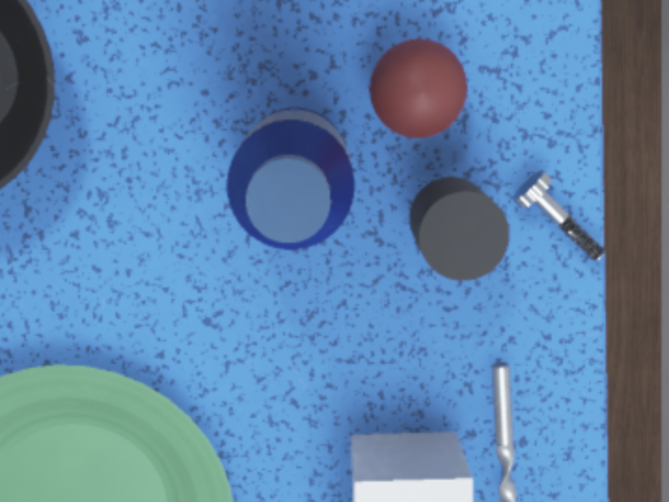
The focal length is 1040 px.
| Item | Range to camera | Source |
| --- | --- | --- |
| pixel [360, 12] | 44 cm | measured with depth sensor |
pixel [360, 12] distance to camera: 44 cm
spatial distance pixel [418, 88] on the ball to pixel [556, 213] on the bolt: 9 cm
